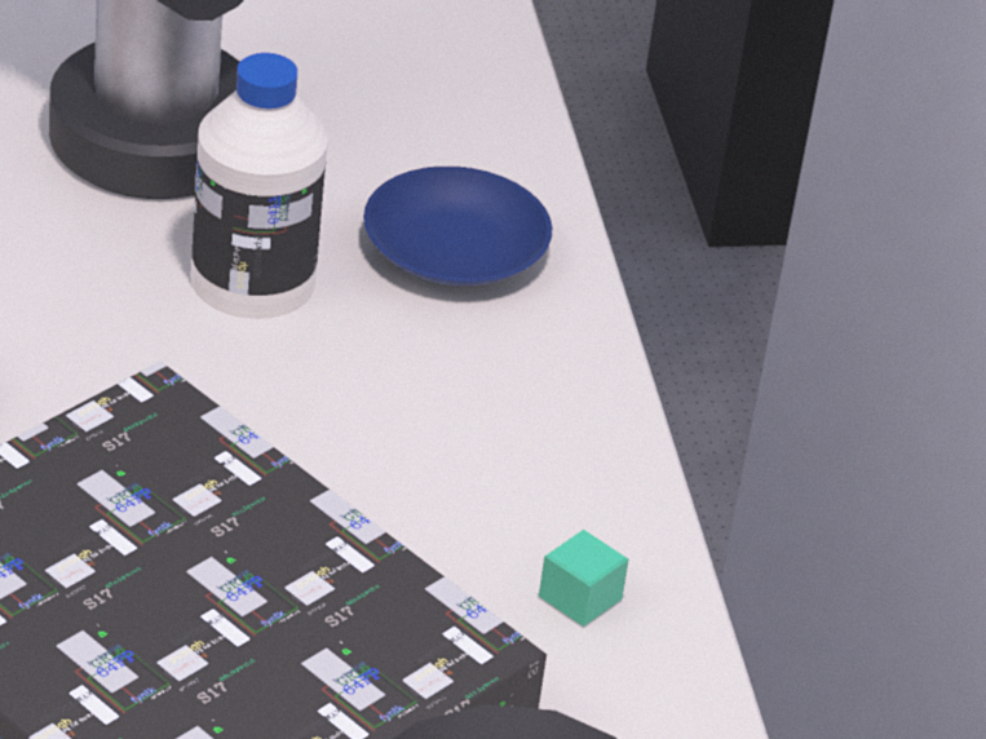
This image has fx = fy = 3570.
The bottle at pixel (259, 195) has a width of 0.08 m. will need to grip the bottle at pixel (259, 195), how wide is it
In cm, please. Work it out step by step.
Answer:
Real span = 8.0 cm (from the question)
Answer: 8.0 cm
